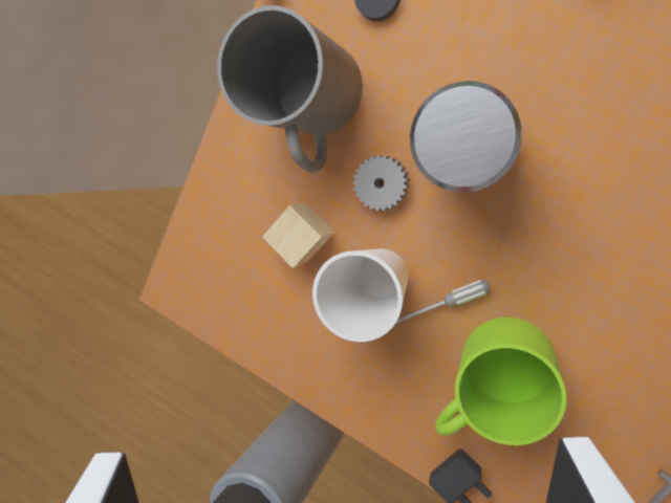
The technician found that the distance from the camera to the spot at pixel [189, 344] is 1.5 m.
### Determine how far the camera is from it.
1.5 m

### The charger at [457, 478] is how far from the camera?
0.494 m

